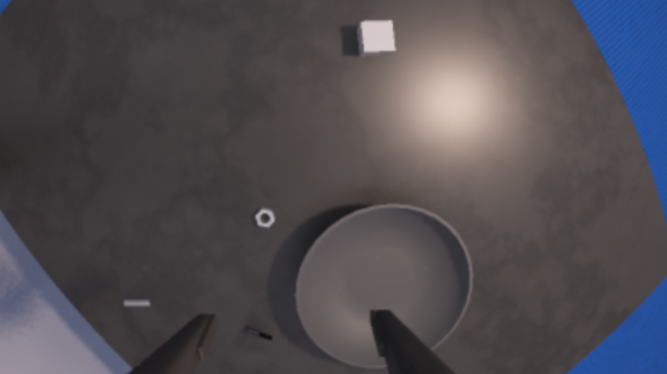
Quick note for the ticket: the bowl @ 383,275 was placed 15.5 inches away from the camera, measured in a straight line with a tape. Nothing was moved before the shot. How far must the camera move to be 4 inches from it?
It works out to 11.5 inches.

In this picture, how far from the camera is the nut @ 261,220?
The depth is 14.7 inches.

